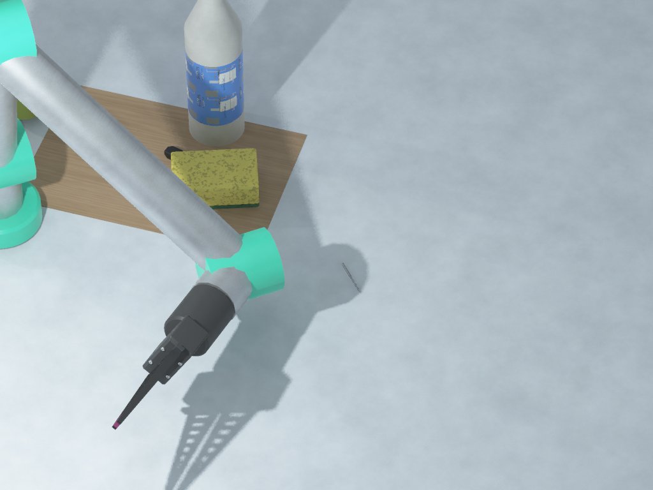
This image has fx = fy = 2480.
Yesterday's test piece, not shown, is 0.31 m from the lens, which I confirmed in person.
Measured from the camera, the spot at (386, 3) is 3.55 m away.
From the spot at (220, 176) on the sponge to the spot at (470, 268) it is 0.35 m.
